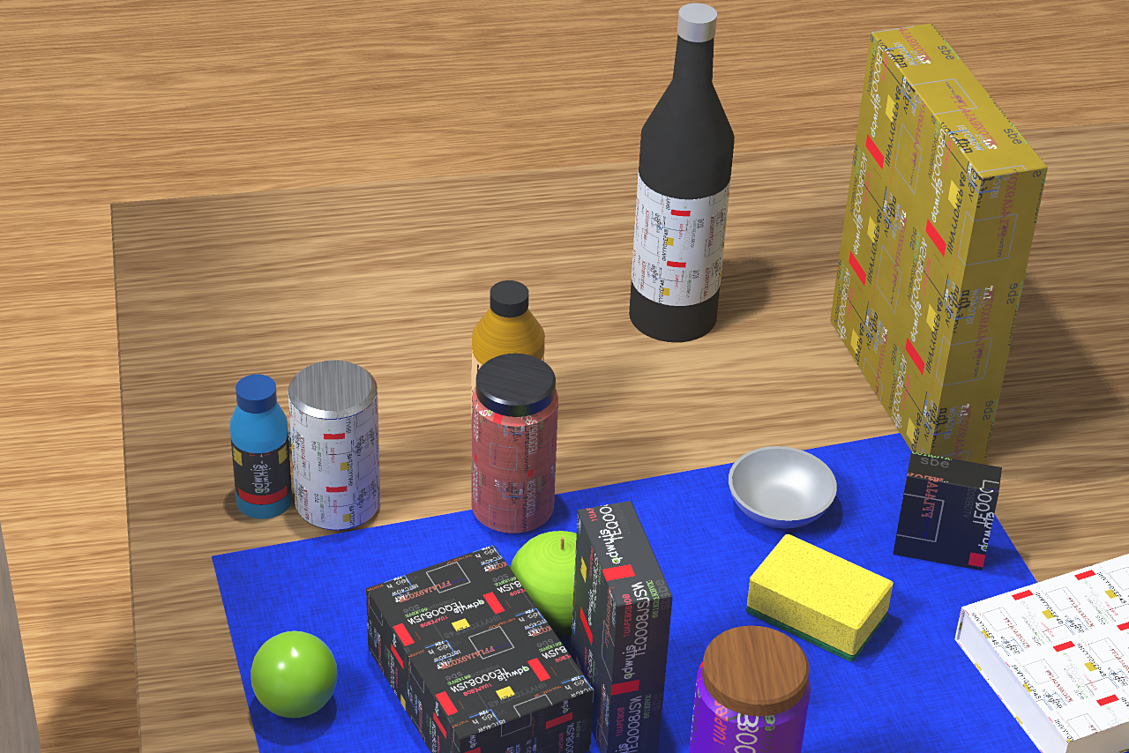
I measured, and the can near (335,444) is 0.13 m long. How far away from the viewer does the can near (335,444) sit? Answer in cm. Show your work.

True span = 13.0 cm, as given
Edges: (332, 360), (336, 529)
Apparent span = √((336 − 332)² + (529 − 360)²) = 169 px
Focal length ≈ 2240 px
Depth = focal length × true span / apparent span = 2240 × 13.0 / 169 = 172.3 cm
